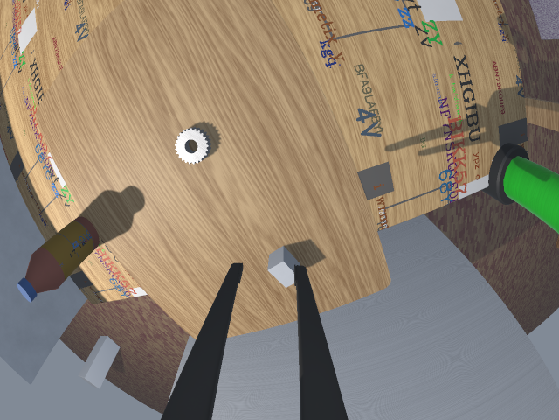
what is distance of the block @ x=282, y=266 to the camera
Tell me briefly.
Measured from the camera, the block @ x=282, y=266 is 25.8 centimetres away.
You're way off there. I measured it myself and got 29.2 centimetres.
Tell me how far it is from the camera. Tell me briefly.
Measured from the camera, the block @ x=282, y=266 is 29.2 centimetres away.
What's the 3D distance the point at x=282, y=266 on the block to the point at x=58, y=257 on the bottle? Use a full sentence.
The straight-line distance between the point at x=282, y=266 on the block and the point at x=58, y=257 on the bottle is 33.6 centimetres.
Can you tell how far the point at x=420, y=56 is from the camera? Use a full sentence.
Seen from the camera, the point at x=420, y=56 lies at a depth of 20.4 centimetres.
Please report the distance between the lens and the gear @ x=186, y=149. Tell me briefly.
The gear @ x=186, y=149 sits 25.4 centimetres from the camera.
